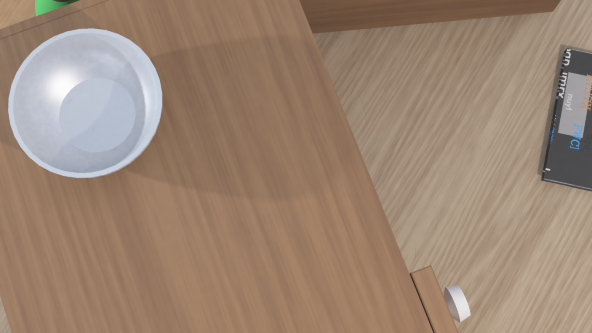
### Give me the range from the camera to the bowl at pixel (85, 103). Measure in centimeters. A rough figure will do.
59

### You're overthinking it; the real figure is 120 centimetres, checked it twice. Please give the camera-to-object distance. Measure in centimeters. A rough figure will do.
120

